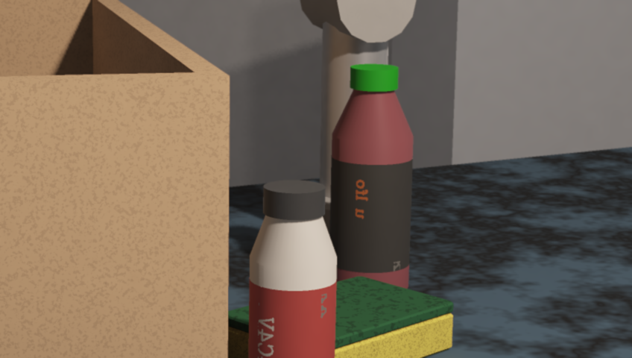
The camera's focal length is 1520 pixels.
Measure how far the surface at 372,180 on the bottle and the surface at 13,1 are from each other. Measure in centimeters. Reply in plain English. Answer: Measured in 3D, the distance from the surface at 372,180 on the bottle to the surface at 13,1 is 29.4 centimetres.
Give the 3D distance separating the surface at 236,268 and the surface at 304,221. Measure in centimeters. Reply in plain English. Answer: The straight-line distance between the surface at 236,268 and the surface at 304,221 is 29.2 centimetres.
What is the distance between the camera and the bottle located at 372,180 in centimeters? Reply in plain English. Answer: In camera coordinates, the bottle located at 372,180 has a depth of 94 centimetres.
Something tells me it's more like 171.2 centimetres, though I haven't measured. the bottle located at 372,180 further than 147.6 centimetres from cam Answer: No
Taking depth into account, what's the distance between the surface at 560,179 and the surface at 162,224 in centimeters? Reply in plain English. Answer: Straight-line distance, the surface at 560,179 to the surface at 162,224: 66.3 centimetres.
